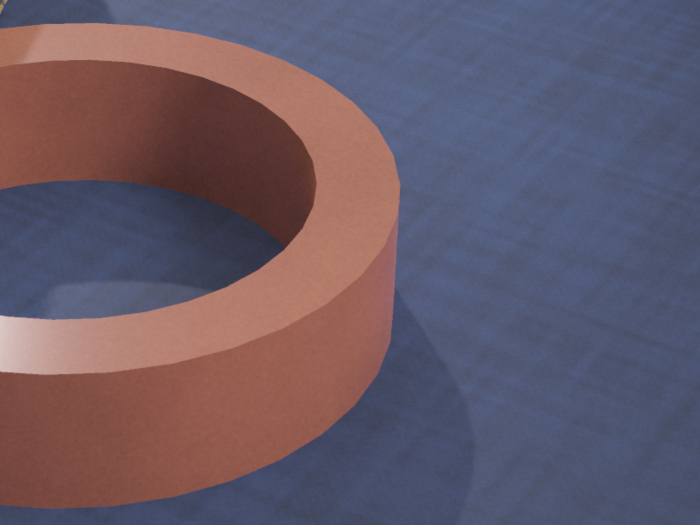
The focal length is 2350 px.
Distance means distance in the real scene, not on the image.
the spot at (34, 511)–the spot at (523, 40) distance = 16.6 cm
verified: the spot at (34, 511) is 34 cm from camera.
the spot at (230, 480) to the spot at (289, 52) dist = 13.1 cm
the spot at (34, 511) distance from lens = 34 cm
